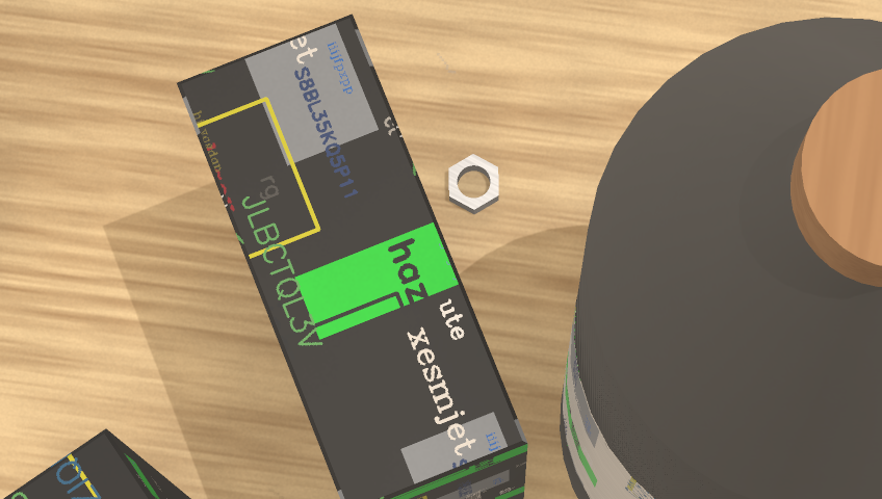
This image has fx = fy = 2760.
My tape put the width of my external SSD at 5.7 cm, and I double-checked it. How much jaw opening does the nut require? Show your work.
Distance ≈ 71.1 cm
Endpoints: (450, 184), (498, 183)
Span in pixels = √((498 - 450)² + (184 - 183)²) = 48 px
True span = distance × span in pixels / focal length = 71.1 × 48 / 2760 = 1.2 cm
